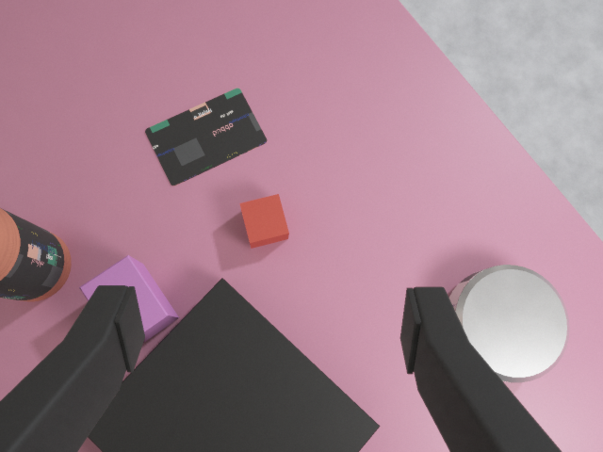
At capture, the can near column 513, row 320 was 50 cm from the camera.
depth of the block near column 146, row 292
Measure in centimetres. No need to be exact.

47

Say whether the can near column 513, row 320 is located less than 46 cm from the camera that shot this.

no

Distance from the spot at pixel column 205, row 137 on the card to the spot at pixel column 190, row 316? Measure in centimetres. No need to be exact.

19

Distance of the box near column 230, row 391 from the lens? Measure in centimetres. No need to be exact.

48

